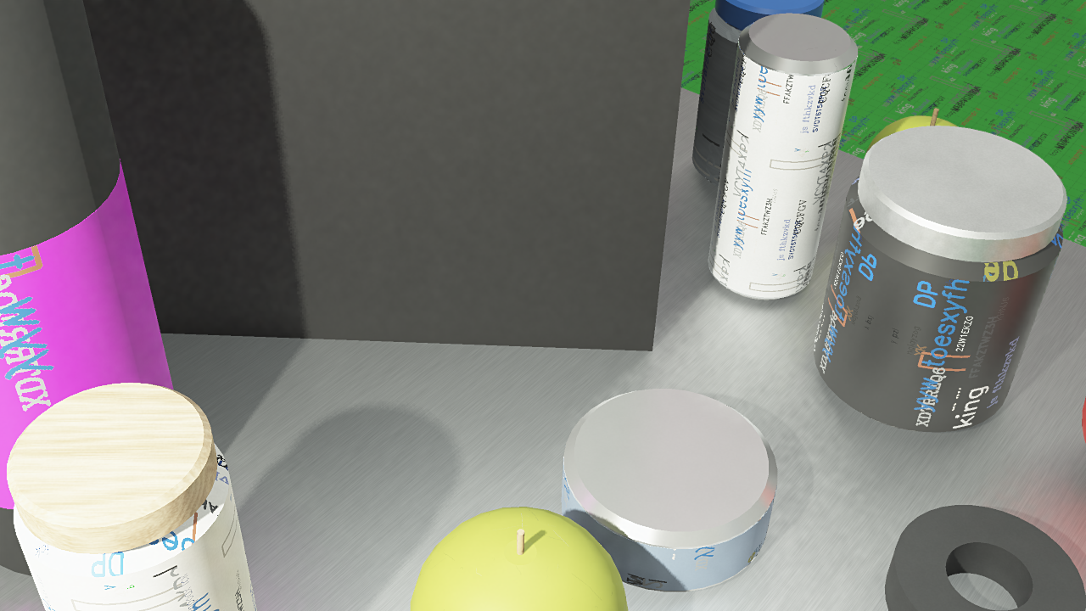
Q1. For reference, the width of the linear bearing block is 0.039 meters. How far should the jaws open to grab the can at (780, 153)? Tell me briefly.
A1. Approximately 0.051 meters.

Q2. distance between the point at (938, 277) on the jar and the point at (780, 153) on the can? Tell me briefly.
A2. Around 0.103 meters, point to point.

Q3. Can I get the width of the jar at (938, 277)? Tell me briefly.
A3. 0.086 meters

